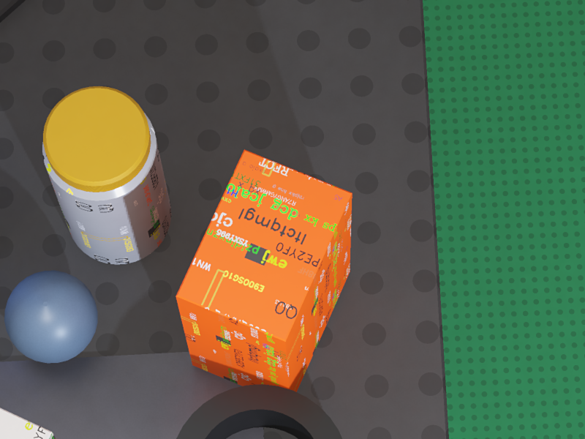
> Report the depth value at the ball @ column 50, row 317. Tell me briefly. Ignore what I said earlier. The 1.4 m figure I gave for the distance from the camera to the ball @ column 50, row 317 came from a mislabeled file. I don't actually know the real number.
I'd say 1.3 m.
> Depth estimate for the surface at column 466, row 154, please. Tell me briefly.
It's roughly 2.28 m from the lens.
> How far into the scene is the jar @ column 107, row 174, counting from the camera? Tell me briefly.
The depth is 1.23 m.
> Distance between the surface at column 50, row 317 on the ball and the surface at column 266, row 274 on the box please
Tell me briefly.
About 0.17 m, straight-line.
